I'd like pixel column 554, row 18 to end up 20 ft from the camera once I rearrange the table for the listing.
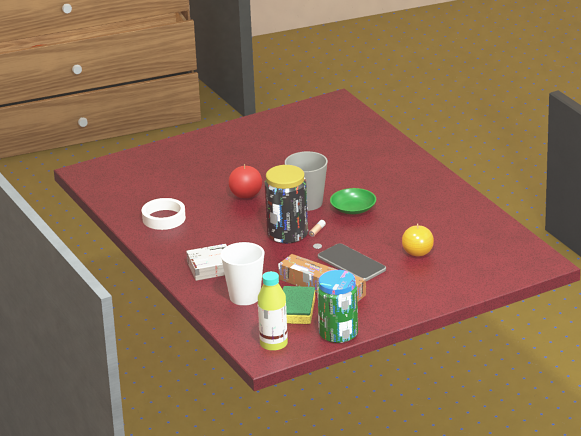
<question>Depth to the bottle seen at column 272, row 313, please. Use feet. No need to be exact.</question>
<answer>13 ft</answer>
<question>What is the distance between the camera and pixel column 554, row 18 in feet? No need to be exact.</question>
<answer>22 ft</answer>
